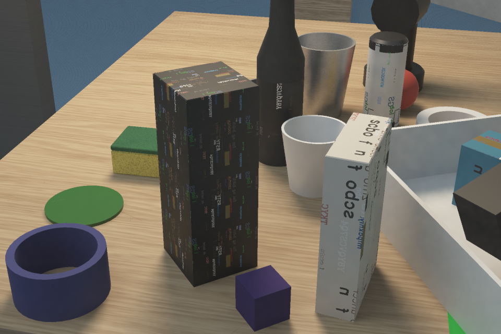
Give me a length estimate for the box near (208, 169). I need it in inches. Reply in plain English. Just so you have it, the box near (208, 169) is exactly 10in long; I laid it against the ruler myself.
From what you told me, 10in.
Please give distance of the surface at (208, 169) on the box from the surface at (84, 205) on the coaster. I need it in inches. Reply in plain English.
I get 11.4in.
